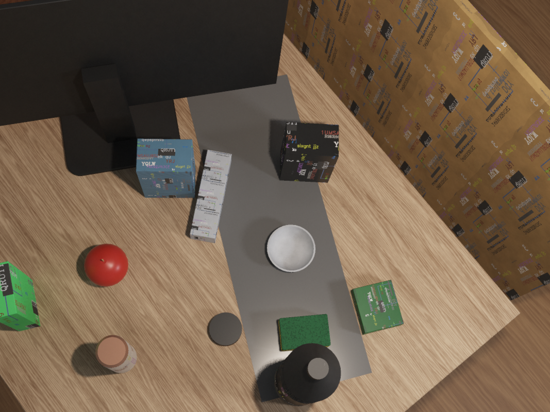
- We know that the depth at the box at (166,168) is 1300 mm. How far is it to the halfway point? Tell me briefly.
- Going by the figure you gave, it's 650 mm.
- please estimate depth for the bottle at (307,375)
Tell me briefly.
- 1091 mm.
